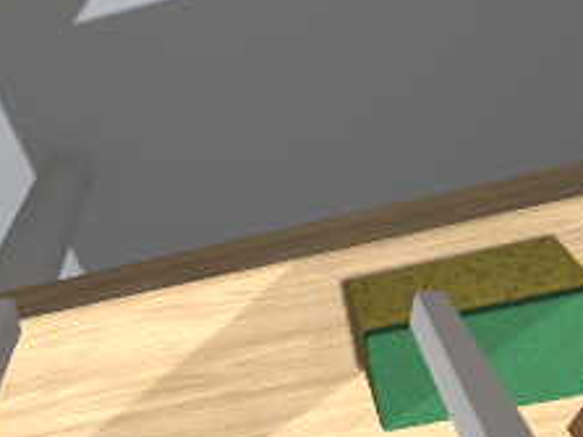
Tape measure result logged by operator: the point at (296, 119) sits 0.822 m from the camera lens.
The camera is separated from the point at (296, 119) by 0.822 m.
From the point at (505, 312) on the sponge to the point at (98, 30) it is 0.662 m.
